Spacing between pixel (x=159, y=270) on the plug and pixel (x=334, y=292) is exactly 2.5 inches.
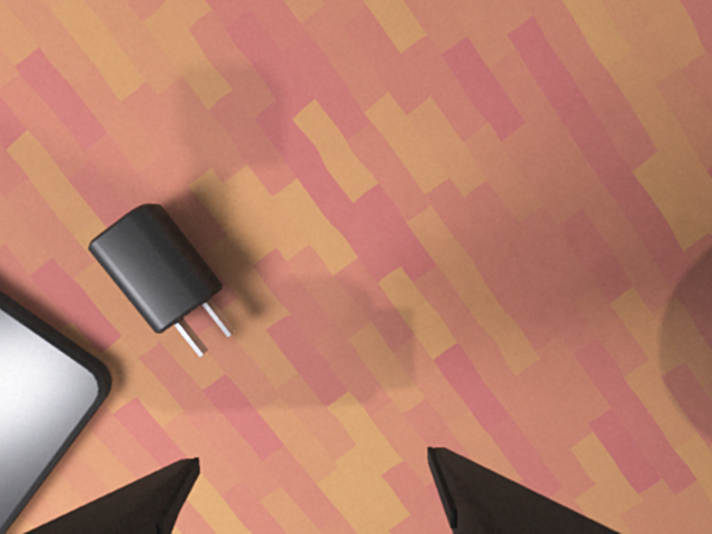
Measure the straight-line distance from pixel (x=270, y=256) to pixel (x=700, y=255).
6.6 inches

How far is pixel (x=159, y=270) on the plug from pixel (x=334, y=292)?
2.5 inches

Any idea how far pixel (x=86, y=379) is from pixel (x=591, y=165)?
8.2 inches

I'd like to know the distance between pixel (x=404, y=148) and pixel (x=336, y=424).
4.4 inches

